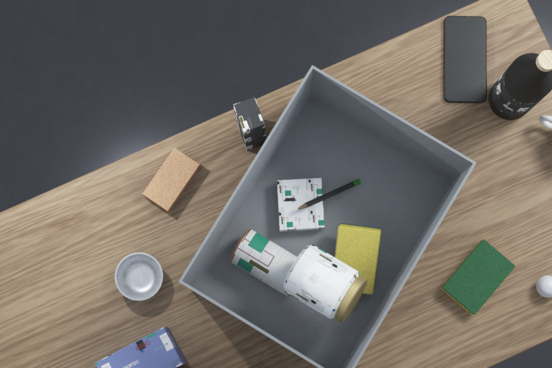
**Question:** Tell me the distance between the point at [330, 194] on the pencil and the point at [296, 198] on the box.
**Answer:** 0.06 meters

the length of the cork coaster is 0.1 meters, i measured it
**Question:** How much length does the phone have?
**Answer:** 0.16 meters

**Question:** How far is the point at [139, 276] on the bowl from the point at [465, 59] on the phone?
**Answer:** 0.68 meters

